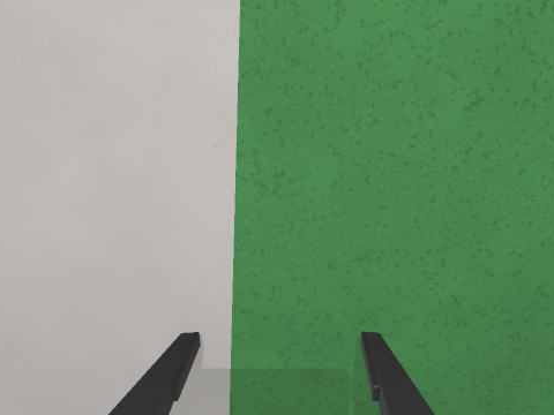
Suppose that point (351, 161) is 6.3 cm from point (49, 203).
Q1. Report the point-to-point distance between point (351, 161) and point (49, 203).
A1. 6.3 cm

